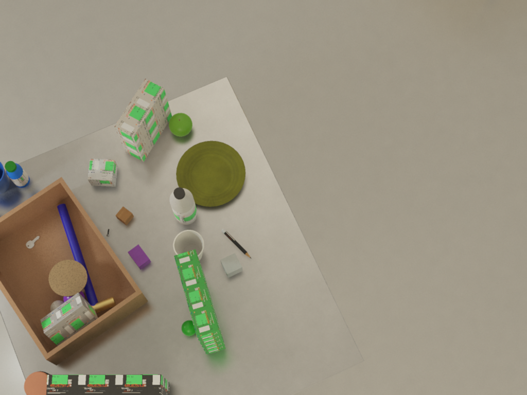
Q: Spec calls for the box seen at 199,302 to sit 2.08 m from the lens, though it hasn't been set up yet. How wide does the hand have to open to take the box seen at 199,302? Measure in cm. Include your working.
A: Depth ≈ 227.3 cm
Endpoints: (188, 305), (211, 298)
Span in the image = √((211 − 188)² + (305 − 298)²) = 24 px
Focal length ≈ 940 px
Physical span = depth × span in the image / focal length = 227.3 × 24 / 940 = 5.8 cm
